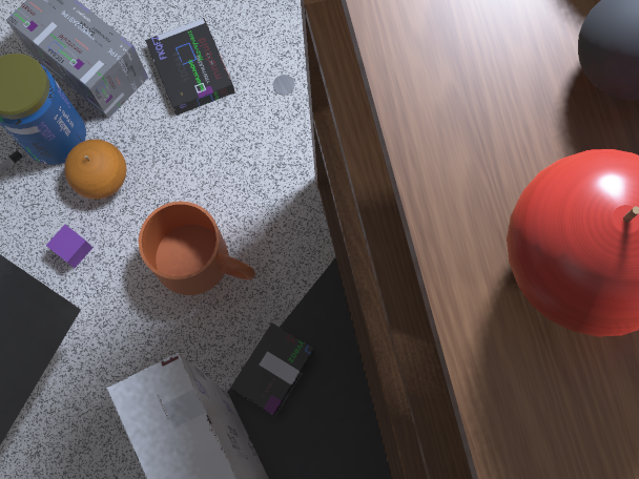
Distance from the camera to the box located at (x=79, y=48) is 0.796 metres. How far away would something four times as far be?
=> 3.184 metres
